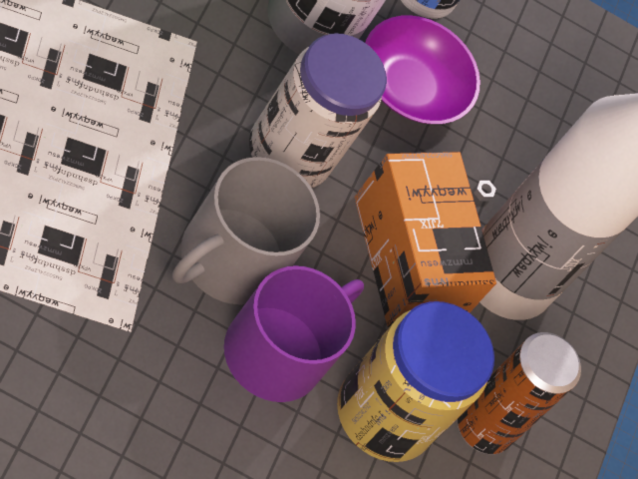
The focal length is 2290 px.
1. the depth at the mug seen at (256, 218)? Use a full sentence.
The camera sees the mug seen at (256, 218) at a depth of 193 cm.
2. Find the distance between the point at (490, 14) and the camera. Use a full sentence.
Along the camera's viewing axis, the point at (490, 14) is 214 cm out.
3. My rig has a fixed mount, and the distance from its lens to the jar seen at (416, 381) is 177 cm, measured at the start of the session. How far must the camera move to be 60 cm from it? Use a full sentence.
That comes to 117 cm.
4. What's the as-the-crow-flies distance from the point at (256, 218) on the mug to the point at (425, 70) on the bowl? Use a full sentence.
A string stretched from the point at (256, 218) on the mug to the point at (425, 70) on the bowl would measure 25 cm.
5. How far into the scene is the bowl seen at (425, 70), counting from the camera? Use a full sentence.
Seen from the camera, the bowl seen at (425, 70) lies at a depth of 208 cm.
